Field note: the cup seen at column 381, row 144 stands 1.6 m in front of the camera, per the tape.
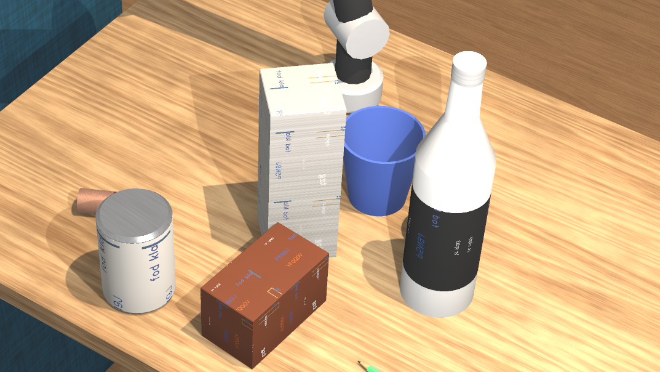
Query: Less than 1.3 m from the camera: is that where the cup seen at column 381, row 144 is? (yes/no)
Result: No.
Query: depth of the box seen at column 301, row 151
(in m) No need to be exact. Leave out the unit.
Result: 1.4
